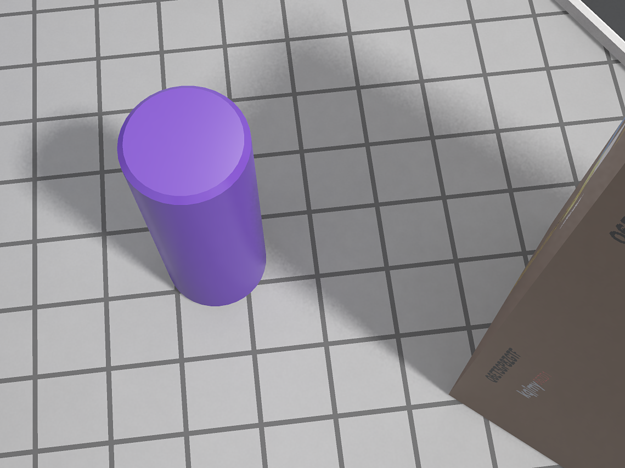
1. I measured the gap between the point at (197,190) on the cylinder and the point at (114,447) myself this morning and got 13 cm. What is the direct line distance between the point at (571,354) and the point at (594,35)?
22 cm
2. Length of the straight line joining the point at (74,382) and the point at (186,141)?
It comes to 13 cm.
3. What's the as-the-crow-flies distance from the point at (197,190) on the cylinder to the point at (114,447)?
Straight line: 13 cm.
